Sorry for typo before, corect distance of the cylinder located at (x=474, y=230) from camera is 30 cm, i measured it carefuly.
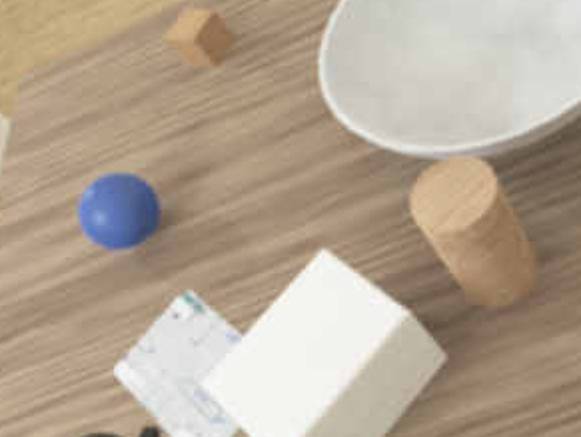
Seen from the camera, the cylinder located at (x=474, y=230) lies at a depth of 30 cm.
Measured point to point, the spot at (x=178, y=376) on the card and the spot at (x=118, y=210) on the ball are 9.8 cm apart.
